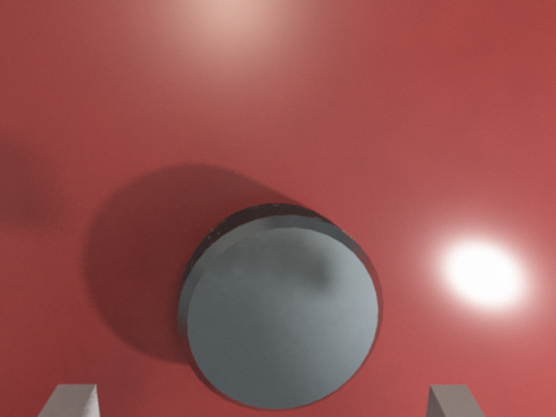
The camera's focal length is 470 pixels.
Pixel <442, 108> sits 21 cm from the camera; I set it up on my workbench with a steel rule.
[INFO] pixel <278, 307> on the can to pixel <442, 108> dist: 12 cm
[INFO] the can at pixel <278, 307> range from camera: 18 cm
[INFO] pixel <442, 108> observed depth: 21 cm
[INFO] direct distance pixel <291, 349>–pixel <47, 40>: 15 cm
